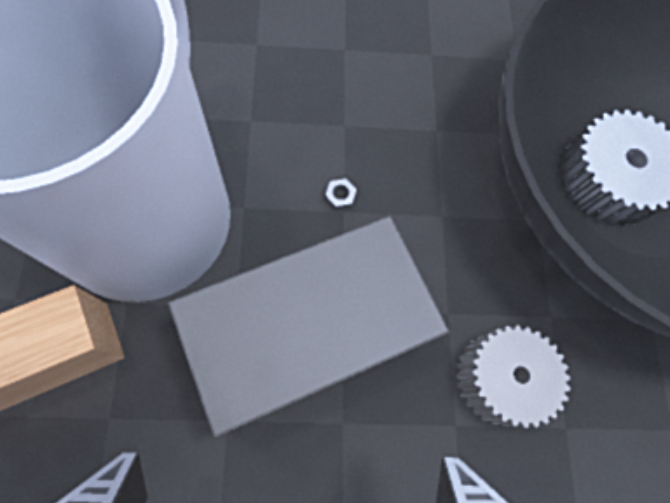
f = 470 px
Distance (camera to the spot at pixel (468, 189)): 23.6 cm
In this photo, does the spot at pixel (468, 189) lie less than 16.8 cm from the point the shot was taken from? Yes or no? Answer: No
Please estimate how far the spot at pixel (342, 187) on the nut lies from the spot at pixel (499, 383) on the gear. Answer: It comes to 11 cm.
